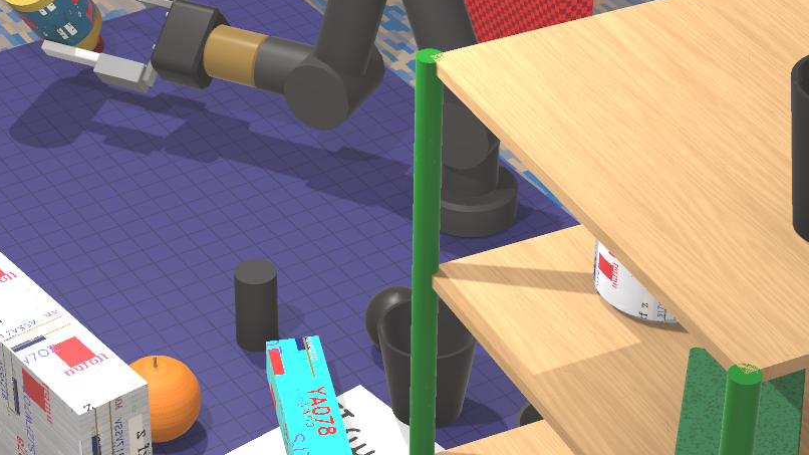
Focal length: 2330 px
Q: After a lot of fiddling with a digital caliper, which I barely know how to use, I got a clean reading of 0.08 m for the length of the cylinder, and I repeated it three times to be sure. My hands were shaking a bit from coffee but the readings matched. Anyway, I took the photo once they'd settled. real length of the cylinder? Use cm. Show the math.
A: Physical size = 8.0 cm (given)
So the length is 8.0 cm.
